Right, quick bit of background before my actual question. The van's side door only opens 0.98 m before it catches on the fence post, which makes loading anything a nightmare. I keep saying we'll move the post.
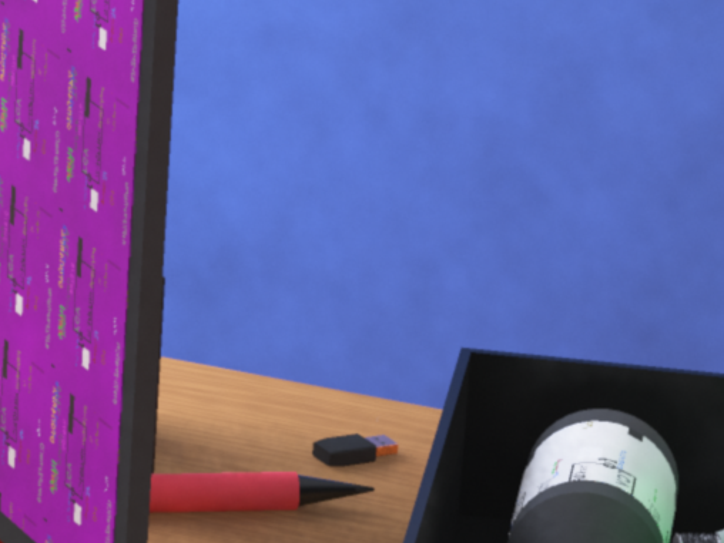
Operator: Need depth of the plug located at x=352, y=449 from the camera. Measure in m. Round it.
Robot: 2.6 m
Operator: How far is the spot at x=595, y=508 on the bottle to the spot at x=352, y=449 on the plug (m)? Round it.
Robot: 0.2 m
